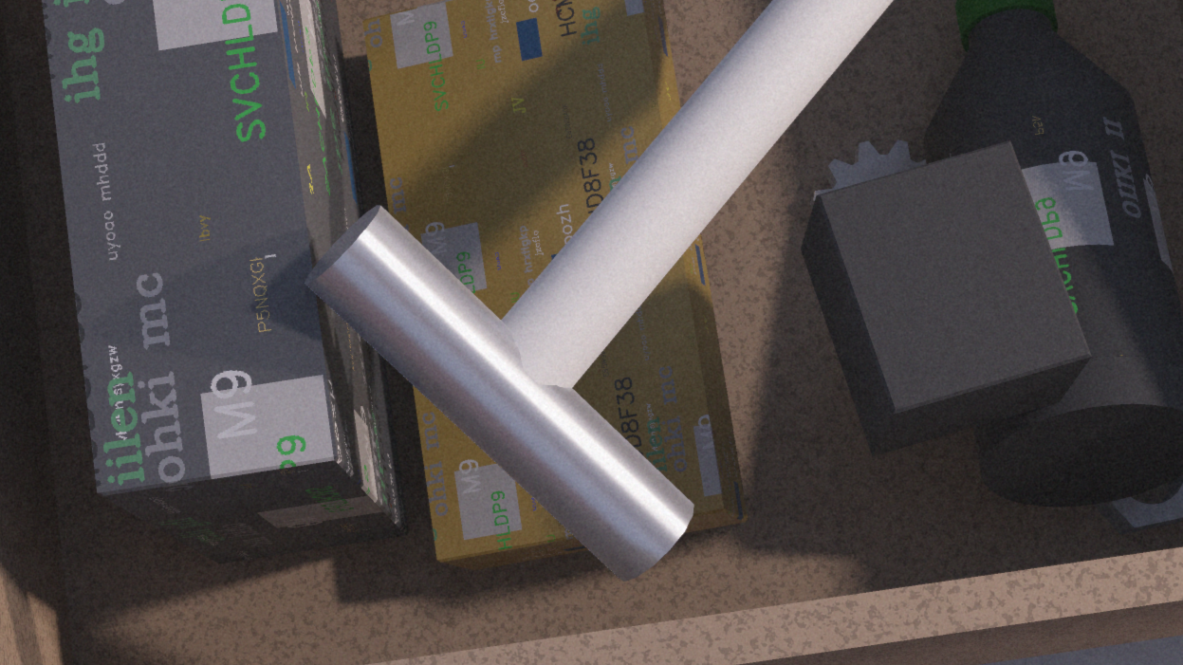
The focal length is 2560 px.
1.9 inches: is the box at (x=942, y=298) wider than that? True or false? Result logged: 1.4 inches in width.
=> false
